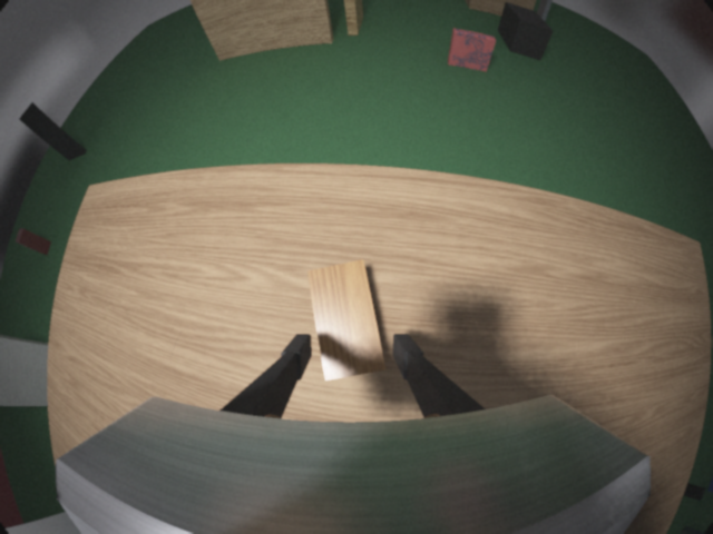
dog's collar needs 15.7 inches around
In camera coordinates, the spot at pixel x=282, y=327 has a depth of 8.6 inches.
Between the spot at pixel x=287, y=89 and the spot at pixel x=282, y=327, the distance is 56.7 inches.
